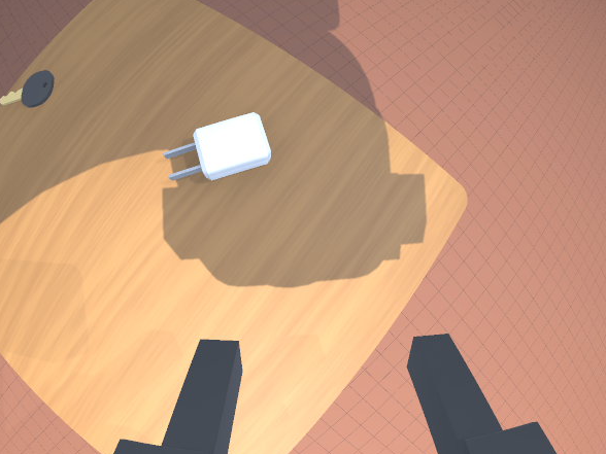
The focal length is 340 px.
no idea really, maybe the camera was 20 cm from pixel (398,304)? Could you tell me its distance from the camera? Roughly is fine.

Roughly 18 cm.

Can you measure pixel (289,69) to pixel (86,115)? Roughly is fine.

Roughly 13 cm.

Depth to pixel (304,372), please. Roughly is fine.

Roughly 17 cm.

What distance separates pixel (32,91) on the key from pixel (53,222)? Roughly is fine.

Roughly 10 cm.

